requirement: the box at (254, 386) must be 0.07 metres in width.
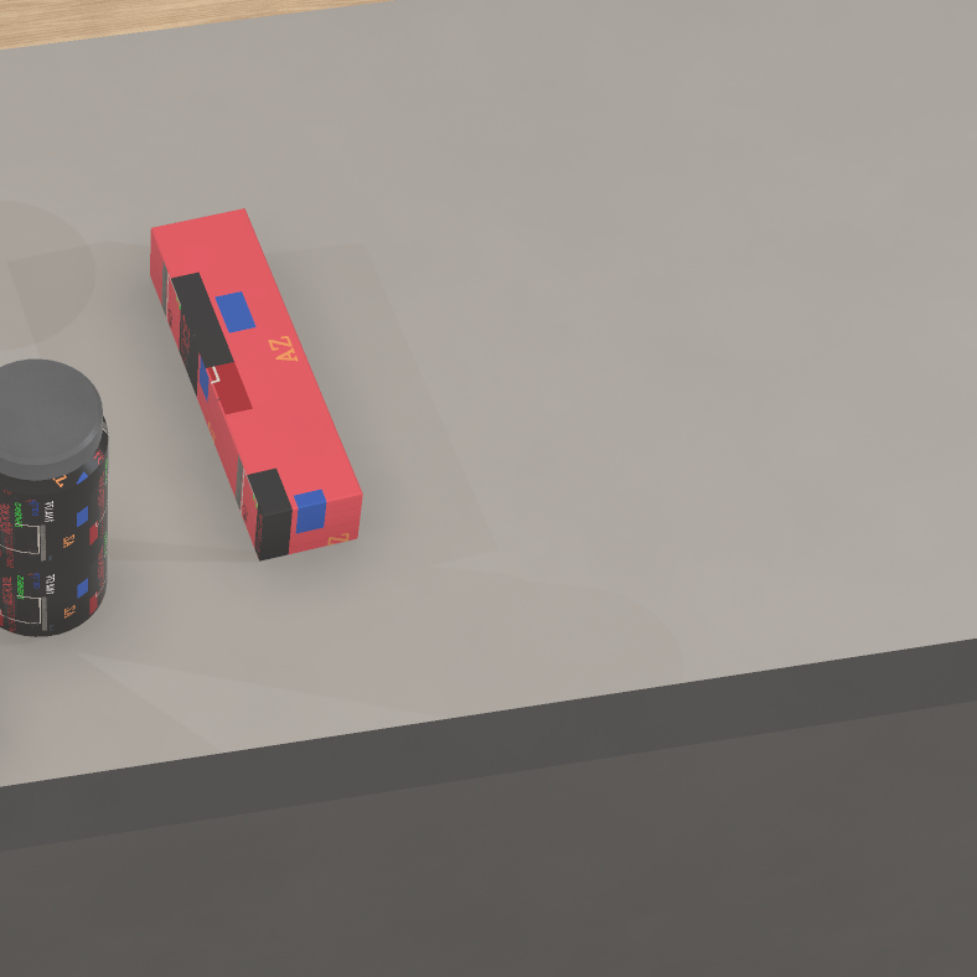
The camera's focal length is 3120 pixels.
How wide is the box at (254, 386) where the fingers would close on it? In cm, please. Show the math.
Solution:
Depth ≈ 150.5 cm
Endpoints: (200, 403), (308, 362)
Size in the image = √((308 - 200)² + (403 - 362)²) = 116 px
Physical size = depth · size in the image / focal length = 150.5 · 116 / 3120 = 5.6 cm
